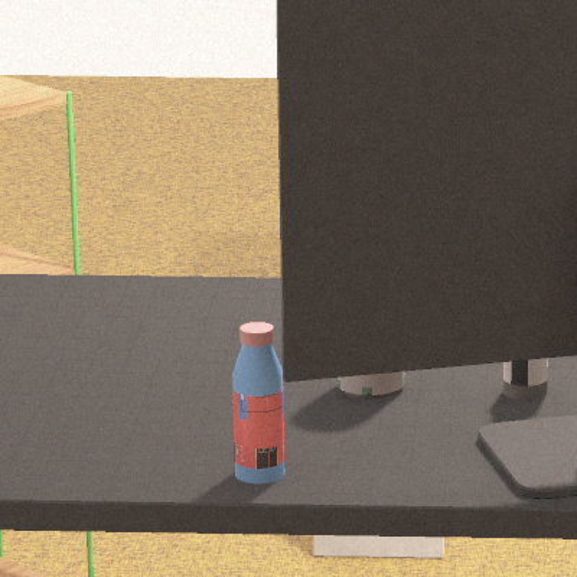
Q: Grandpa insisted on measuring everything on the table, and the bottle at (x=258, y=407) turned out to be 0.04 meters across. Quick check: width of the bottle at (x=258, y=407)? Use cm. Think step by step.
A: Actual span = 4.0 cm (your figure)
No estimate is needed, so the answer is 4.0 cm.
